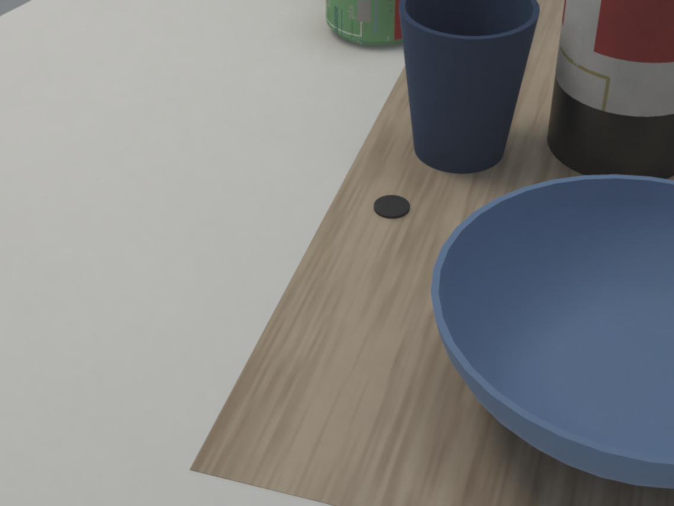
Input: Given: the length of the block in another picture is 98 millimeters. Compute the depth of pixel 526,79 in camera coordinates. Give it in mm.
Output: 644 millimetres
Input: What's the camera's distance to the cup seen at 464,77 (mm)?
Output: 524 millimetres
